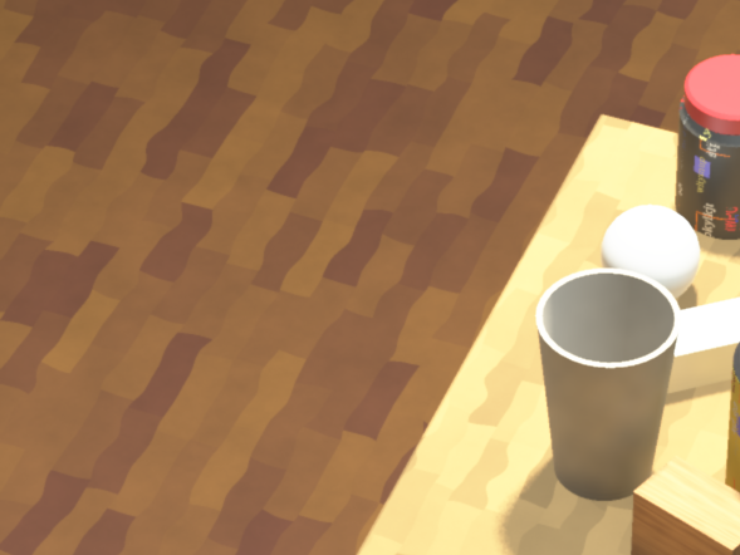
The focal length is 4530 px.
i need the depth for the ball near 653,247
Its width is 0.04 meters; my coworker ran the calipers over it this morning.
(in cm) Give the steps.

True span: about 4.0 cm (from the question)
Endpoints: (609, 227), (698, 265)
Span in the image = sqrt((698 - 609)^2 + (265 - 227)^2) = 97 px
Distance from the camera = focal length * true span / span in the image = 4530 * 4.0 / 97 = 186.8 cm
